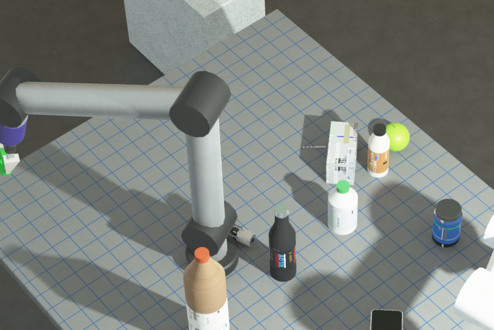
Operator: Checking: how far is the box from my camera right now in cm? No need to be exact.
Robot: 351 centimeters
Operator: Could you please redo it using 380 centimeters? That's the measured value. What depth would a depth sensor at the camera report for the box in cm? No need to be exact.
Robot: 380 centimeters
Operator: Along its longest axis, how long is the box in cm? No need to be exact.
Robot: 16 centimeters
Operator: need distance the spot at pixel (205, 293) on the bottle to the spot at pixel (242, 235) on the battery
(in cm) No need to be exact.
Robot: 40 centimeters
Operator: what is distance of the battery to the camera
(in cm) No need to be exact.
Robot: 370 centimeters
